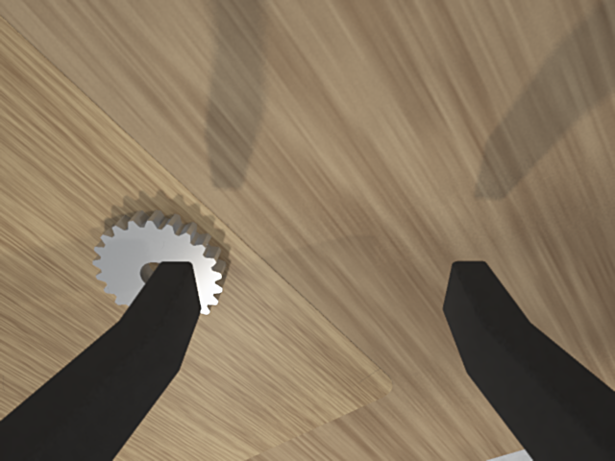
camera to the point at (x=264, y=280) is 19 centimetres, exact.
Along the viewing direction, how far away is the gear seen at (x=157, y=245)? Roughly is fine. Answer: 17 centimetres.
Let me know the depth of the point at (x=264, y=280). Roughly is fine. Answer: 19 centimetres.
